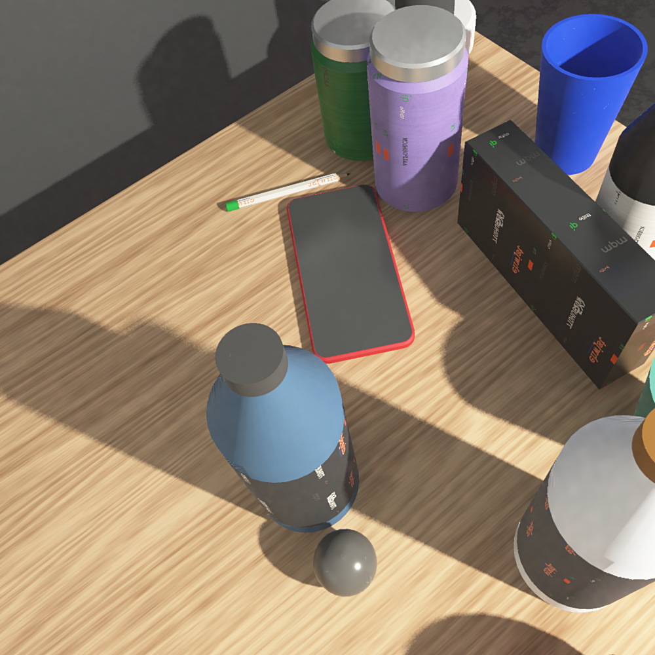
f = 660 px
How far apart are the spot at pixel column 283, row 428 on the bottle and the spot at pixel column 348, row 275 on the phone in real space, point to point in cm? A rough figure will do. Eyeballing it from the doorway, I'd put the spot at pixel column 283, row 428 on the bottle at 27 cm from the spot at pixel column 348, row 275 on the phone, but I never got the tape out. 23 cm
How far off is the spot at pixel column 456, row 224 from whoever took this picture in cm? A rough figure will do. Roughly 54 cm from the viewpoint.
